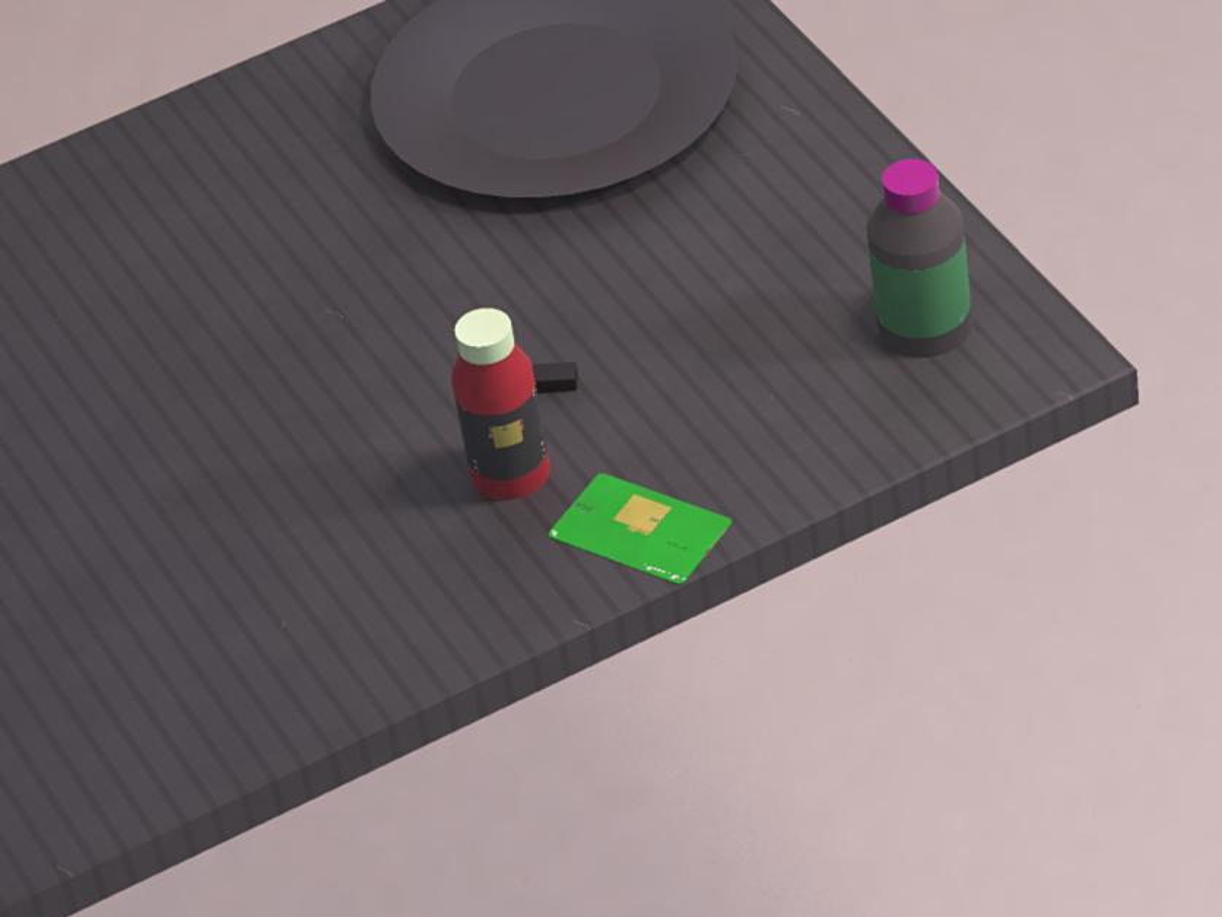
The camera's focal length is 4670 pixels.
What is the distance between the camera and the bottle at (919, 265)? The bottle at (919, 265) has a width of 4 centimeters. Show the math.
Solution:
Real size = 4.0 cm, as given
Opposite edges: (871, 262), (965, 254)
Size in pixels = sqrt((965 - 871)^2 + (262 - 254)^2) = 94 px
Depth = focal length * real size / size in pixels = 4670 * 4.0 / 94 = 198.7 cm
